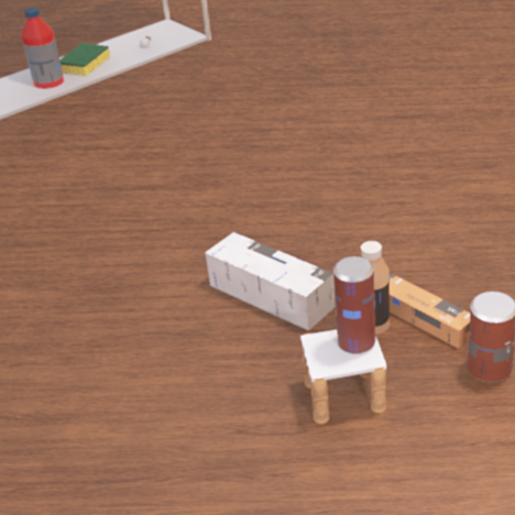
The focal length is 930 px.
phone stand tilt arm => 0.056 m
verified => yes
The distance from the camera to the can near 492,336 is 1.3 m.
